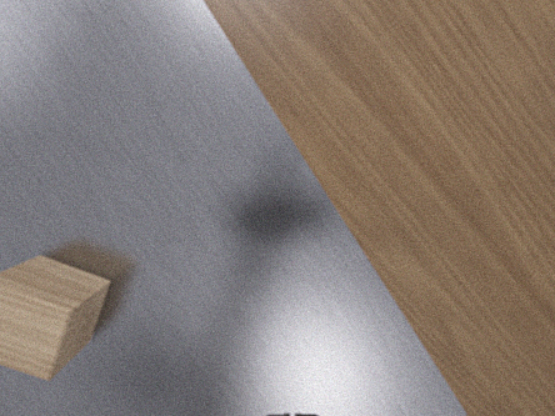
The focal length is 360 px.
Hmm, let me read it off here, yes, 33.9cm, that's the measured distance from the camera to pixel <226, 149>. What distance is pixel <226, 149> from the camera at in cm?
The camera depth at pixel <226, 149> is 33.9cm.
